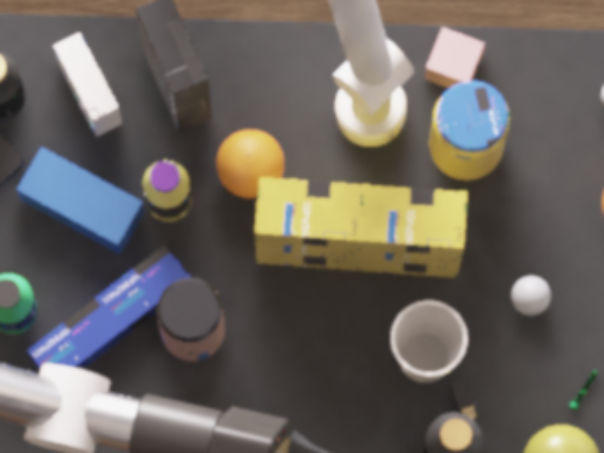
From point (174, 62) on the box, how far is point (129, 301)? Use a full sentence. The straight-line distance between point (174, 62) on the box and point (129, 301) is 0.26 m.
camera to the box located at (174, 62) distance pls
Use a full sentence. The range from the camera to the box located at (174, 62) is 3.53 m.
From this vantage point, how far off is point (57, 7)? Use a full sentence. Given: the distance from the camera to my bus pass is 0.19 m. The z-distance from the camera to point (57, 7) is 4.46 m.
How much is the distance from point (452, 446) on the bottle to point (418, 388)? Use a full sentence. Between point (452, 446) on the bottle and point (418, 388), the distance is 0.17 m.
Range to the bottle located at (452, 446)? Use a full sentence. The depth of the bottle located at (452, 446) is 3.47 m.
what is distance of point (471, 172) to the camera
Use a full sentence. Point (471, 172) sits 3.64 m from the camera.
